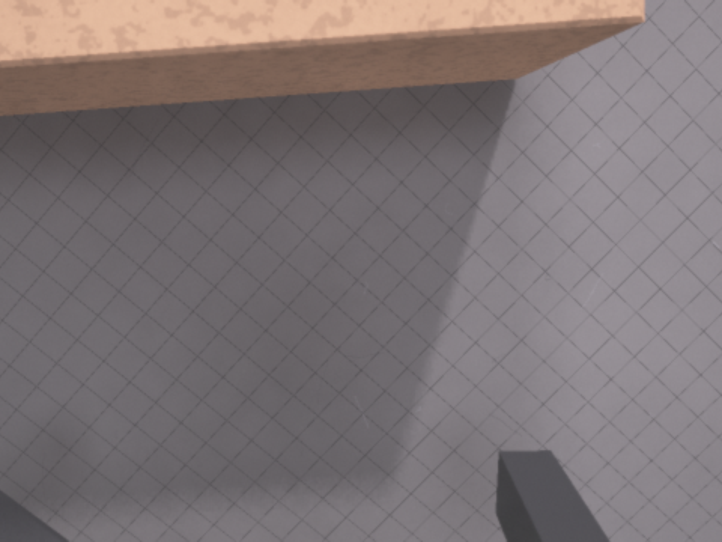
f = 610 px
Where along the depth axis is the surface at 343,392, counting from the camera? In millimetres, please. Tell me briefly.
The surface at 343,392 sits about 167 millimeters away.
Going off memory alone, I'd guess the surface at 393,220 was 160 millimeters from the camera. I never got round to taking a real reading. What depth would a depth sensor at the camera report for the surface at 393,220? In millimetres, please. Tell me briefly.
Somewhere near 158 millimeters.
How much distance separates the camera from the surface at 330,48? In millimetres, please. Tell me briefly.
Close to 91 millimeters.
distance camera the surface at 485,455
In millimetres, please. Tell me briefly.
I'd say 172 millimeters.
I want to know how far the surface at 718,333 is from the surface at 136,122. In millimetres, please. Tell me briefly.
I'd say 164 millimeters.
